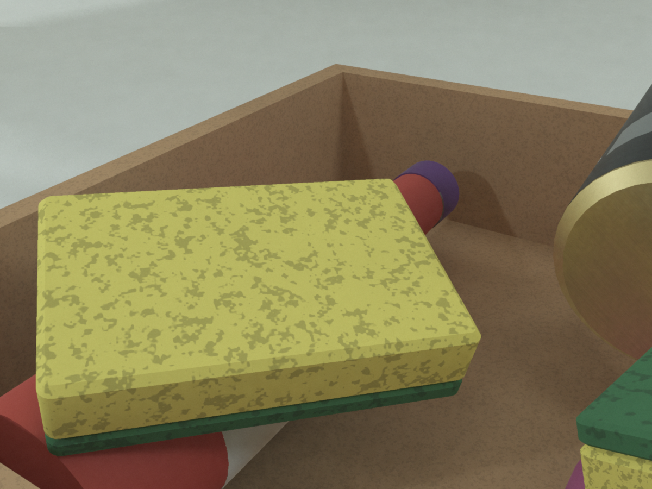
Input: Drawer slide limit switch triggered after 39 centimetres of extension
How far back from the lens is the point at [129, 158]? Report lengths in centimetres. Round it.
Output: 29
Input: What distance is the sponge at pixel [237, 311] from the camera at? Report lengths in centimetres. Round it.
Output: 18
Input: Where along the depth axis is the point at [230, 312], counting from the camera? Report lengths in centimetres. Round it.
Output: 18
